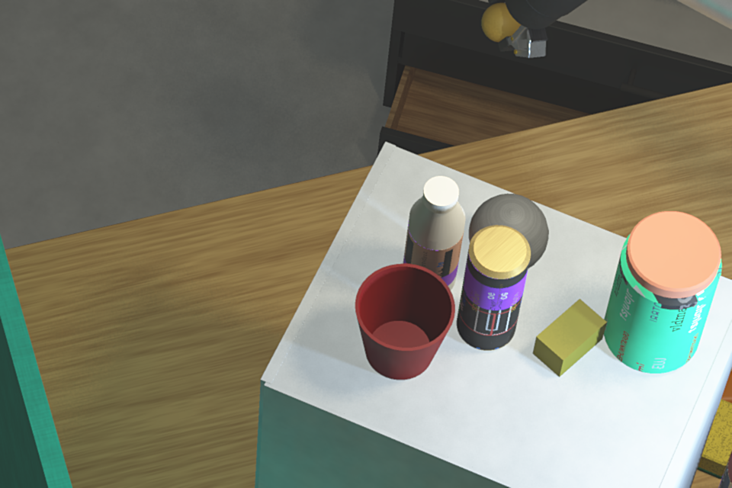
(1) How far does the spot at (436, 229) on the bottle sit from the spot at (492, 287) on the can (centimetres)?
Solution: 7 centimeters
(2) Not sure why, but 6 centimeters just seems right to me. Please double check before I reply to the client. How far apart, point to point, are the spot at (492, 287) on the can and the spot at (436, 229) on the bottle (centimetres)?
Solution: 7 centimeters
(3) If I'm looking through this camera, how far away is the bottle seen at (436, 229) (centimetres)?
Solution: 253 centimeters
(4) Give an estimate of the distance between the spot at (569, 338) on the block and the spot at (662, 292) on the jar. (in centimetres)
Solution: 13 centimeters
